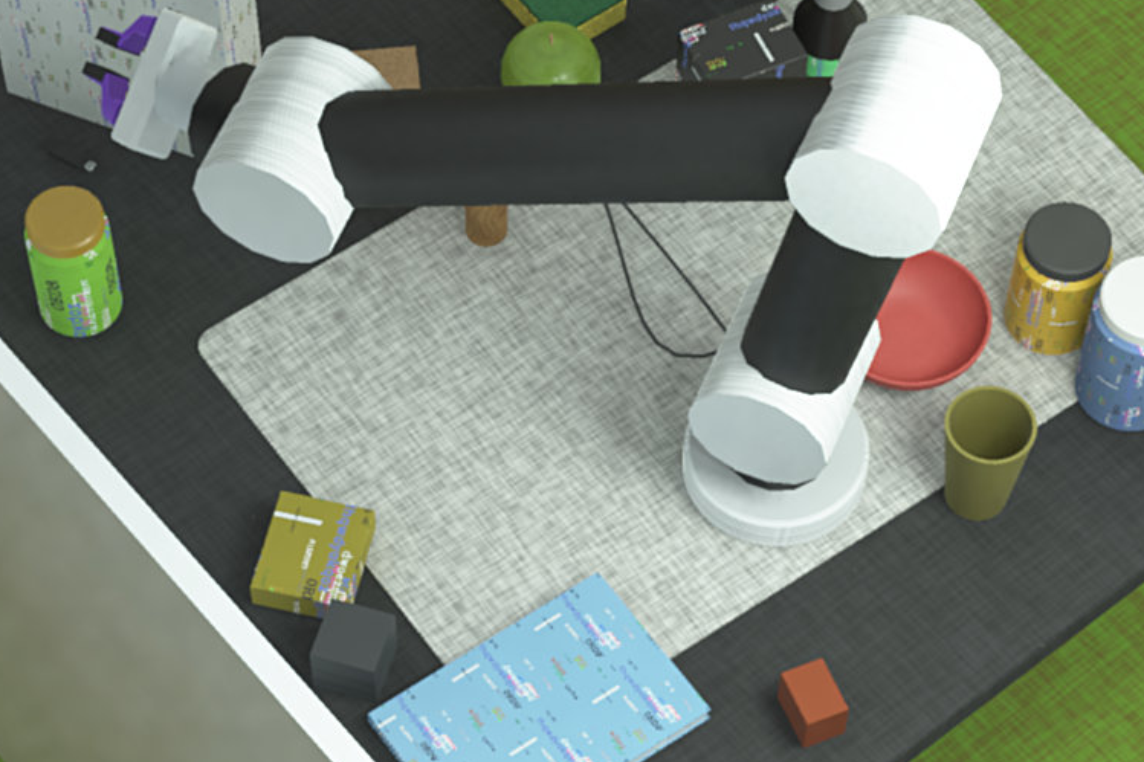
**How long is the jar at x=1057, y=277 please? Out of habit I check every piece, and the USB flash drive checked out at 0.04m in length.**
0.12m

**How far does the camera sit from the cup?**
2.64m

